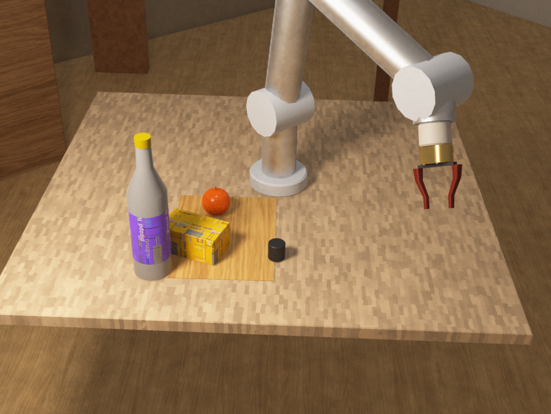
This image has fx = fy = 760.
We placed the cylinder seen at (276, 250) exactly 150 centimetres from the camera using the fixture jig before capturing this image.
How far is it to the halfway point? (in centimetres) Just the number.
75

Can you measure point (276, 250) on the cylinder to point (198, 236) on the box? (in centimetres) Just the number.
16

